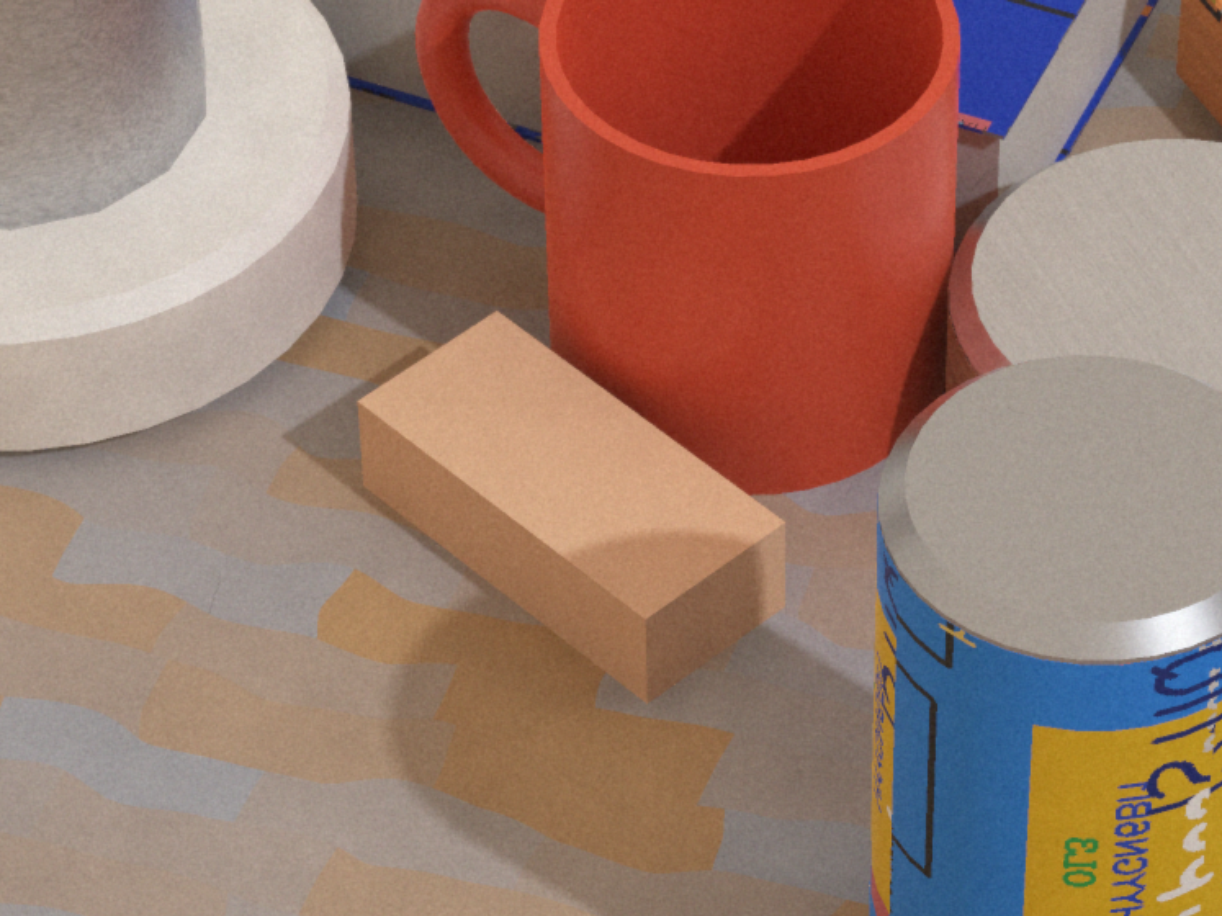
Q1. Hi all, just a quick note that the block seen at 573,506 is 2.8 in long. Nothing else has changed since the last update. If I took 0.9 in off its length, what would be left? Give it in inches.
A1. 1.9

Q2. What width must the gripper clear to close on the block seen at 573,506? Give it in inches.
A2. 1.4

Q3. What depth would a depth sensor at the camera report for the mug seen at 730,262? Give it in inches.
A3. 35.4

